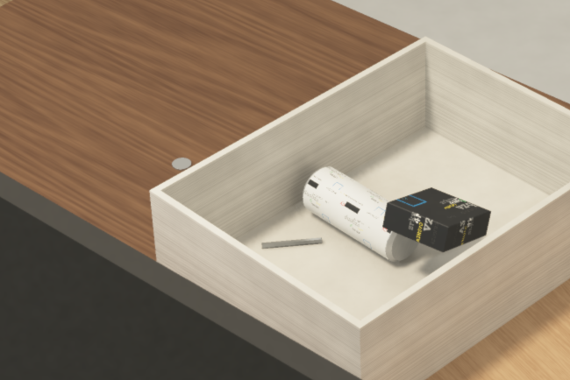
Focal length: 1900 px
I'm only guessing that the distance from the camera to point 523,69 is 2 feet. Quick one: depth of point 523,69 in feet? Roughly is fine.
11
